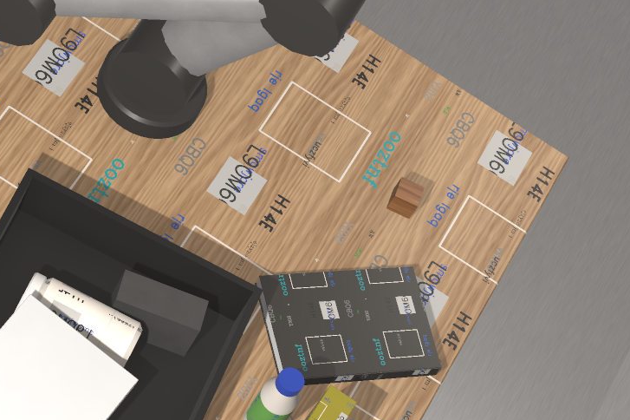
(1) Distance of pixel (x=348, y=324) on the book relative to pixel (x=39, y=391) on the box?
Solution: Estimated: 0.42 metres.
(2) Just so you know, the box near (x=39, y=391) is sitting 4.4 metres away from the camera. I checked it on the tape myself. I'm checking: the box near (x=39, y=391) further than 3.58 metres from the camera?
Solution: yes
